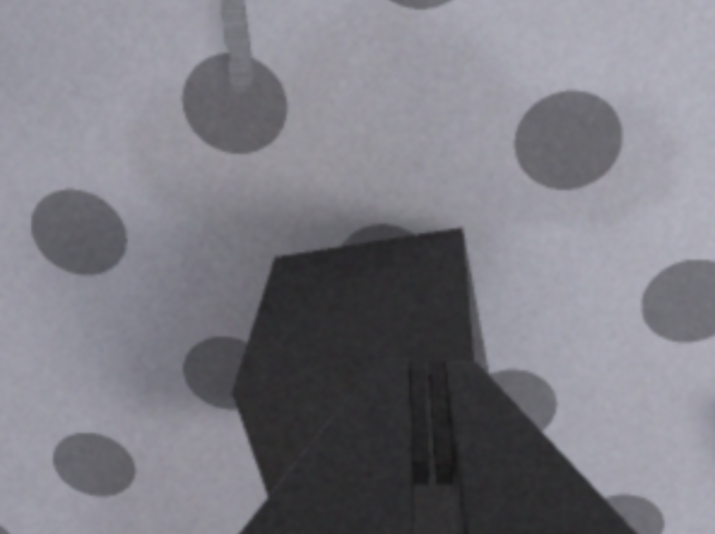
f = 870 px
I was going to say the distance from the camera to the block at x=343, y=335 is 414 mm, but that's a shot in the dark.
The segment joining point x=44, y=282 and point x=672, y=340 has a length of 175 mm.
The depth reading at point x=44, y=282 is 244 mm.
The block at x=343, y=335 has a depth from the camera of 194 mm.
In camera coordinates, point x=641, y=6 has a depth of 195 mm.
